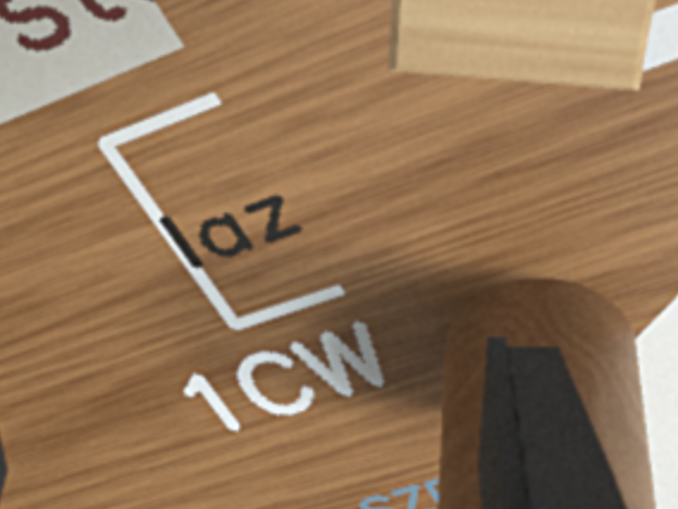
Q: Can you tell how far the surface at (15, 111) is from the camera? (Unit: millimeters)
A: 193 millimeters
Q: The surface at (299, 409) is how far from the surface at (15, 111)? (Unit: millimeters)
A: 71 millimeters
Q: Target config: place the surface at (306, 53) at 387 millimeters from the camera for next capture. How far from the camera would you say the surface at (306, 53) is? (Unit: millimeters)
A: 182 millimeters
